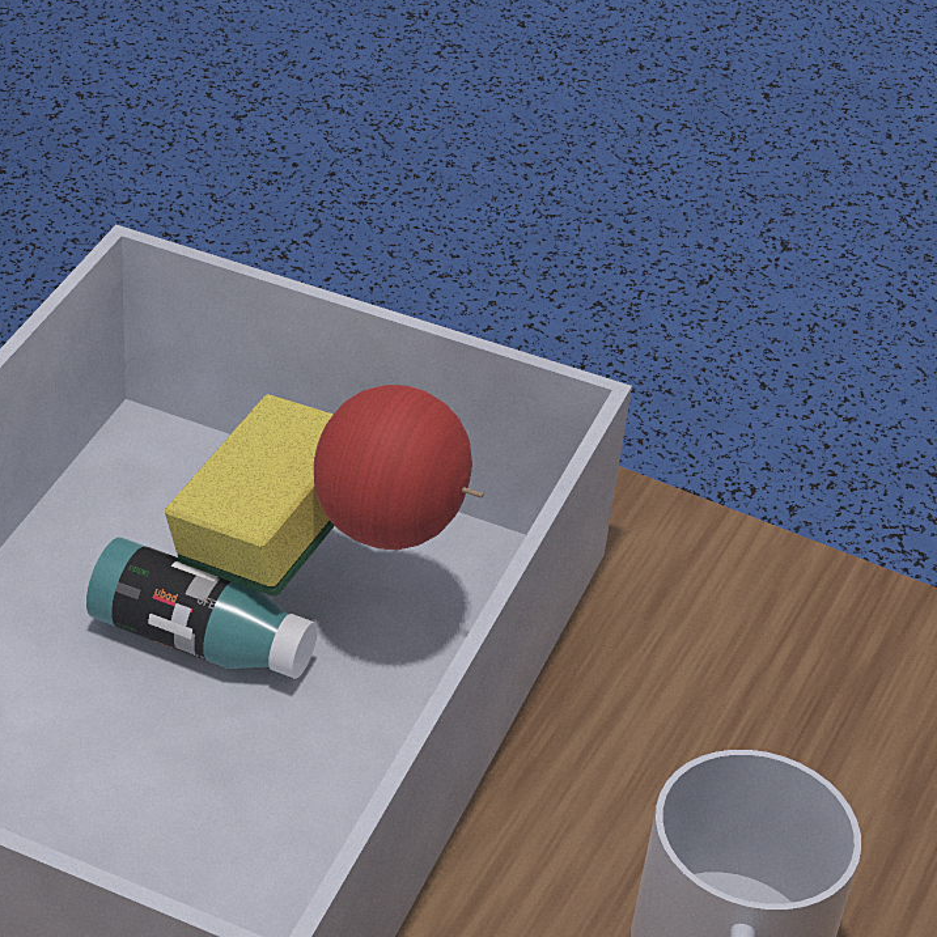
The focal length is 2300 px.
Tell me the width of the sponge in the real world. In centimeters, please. 9.2 cm
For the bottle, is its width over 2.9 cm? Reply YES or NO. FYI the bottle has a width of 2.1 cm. NO
